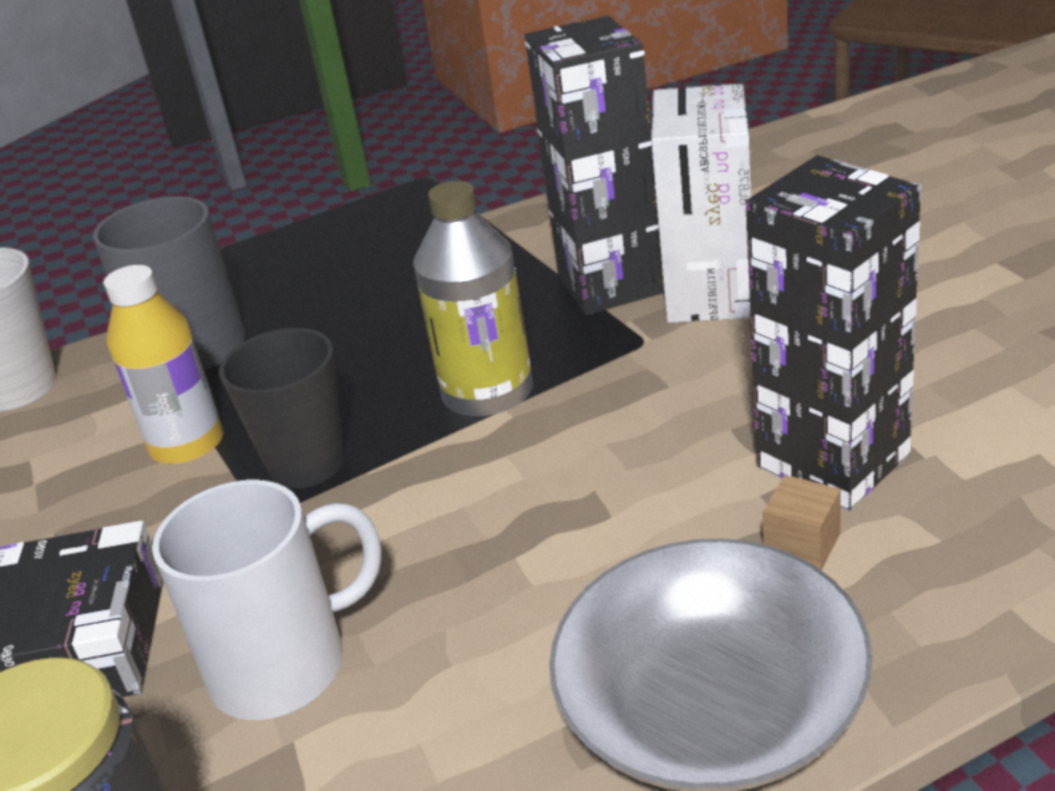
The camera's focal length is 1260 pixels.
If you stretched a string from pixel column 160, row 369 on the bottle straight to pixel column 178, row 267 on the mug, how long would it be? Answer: The direct distance between pixel column 160, row 369 on the bottle and pixel column 178, row 267 on the mug works out to 116 mm.
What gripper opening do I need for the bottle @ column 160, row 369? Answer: The width of the bottle @ column 160, row 369 is 51 mm.
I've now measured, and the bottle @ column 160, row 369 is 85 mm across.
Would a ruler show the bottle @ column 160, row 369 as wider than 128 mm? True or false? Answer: False.
